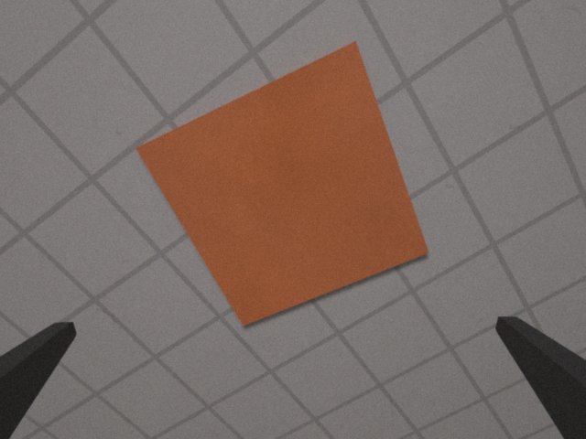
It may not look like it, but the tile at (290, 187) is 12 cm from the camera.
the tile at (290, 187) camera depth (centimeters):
12
